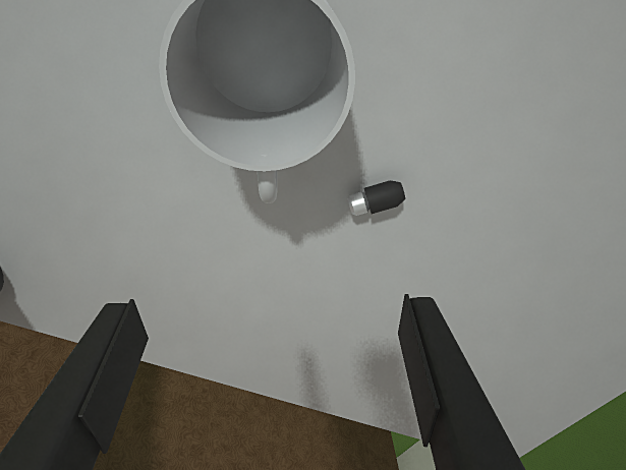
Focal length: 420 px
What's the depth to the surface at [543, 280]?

0.39 m.

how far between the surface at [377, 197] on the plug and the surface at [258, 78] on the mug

0.115 m.

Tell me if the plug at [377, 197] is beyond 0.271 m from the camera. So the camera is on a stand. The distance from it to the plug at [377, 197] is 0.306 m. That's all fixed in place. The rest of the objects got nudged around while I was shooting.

Yes.

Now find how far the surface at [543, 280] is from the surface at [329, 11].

0.327 m.

